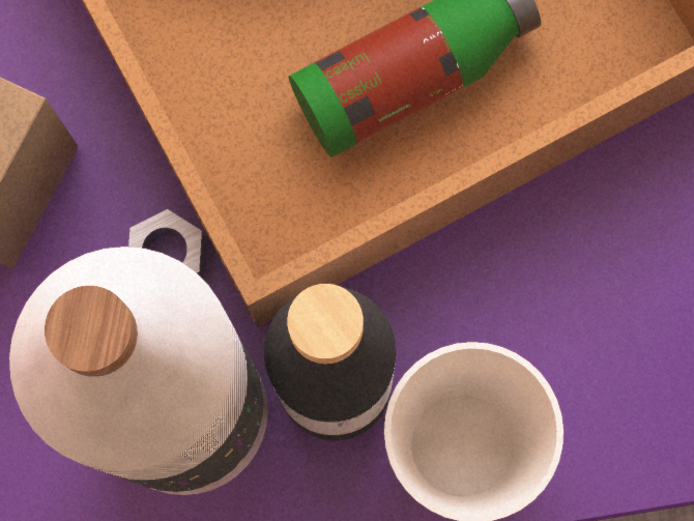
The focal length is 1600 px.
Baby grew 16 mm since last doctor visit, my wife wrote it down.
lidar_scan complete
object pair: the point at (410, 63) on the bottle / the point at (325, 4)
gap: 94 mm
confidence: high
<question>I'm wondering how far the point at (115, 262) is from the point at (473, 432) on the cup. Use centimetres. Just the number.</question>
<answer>32.9</answer>
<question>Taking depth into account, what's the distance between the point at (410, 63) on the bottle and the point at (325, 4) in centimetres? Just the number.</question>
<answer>9.4</answer>
